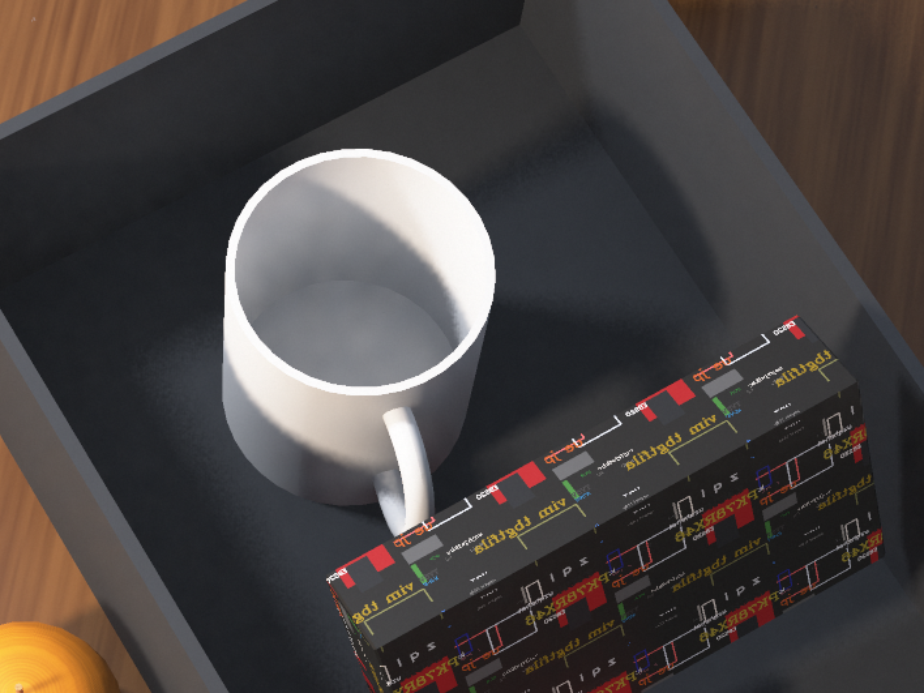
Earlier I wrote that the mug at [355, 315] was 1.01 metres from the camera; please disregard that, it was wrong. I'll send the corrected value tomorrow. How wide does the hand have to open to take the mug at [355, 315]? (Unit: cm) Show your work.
Depth ≈ 103.2 cm
Opposite edges: (224, 305), (476, 364)
Span in pixels = √((476 − 224)² + (364 − 305)²) = 259 px
Focal length ≈ 3070 px
Real span = depth × span in pixels ÷ focal length = 103.2 × 259 ÷ 3070 = 8.7 cm
